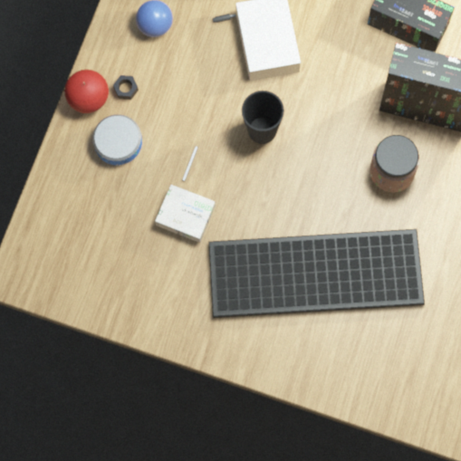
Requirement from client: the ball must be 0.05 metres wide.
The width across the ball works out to 0.06 metres.
